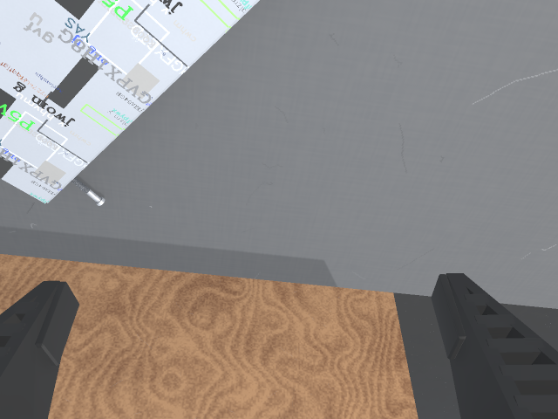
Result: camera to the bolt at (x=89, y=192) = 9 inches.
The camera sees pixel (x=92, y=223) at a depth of 9.8 inches.
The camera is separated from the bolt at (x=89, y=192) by 9 inches.
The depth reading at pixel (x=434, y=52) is 7.1 inches.
